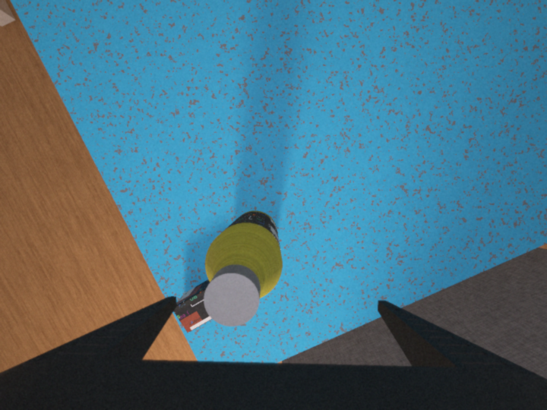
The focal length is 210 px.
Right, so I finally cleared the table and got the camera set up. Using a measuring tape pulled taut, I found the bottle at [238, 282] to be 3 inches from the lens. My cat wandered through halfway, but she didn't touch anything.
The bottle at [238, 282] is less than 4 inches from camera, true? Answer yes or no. yes
